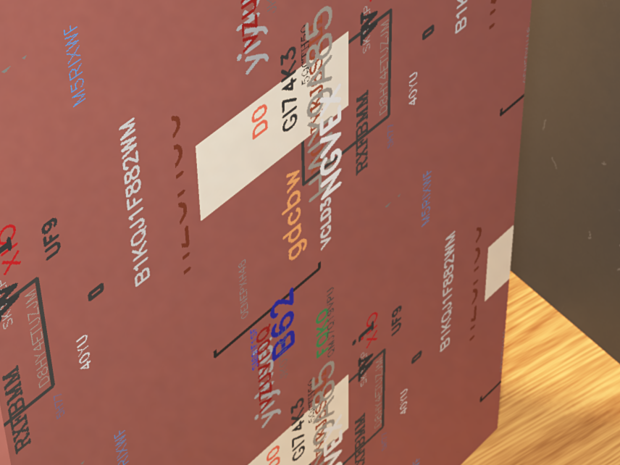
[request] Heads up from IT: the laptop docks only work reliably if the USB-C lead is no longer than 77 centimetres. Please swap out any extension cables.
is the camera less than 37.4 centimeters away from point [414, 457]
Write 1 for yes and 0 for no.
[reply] 0
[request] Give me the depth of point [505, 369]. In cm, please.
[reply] Approximately 64.1 centimeters.
